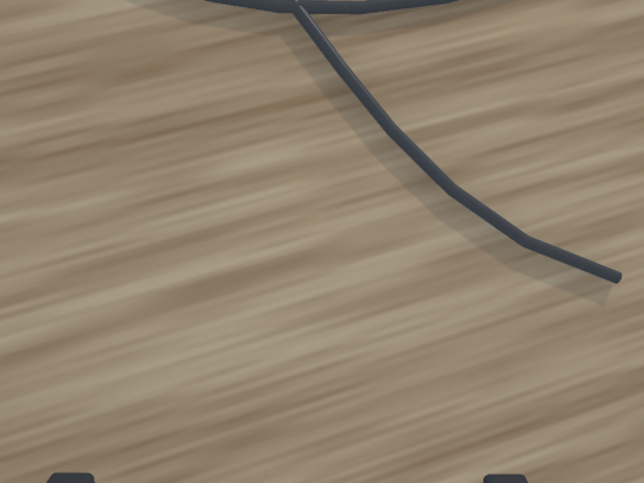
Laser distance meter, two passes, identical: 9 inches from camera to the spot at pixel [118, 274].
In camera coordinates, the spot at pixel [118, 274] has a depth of 9 inches.
